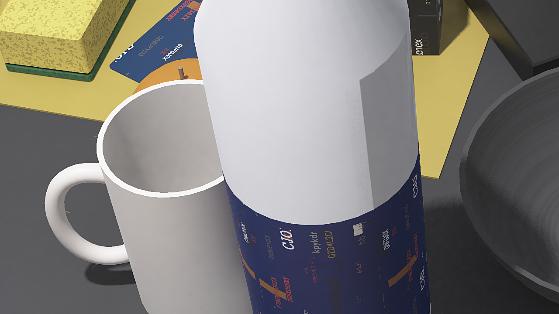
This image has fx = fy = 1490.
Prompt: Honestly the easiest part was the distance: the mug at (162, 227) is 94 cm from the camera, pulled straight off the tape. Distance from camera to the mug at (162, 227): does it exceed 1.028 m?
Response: No.

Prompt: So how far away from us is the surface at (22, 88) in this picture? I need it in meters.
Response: 1.213 m.

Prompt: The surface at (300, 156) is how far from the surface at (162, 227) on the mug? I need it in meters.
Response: 0.191 m.

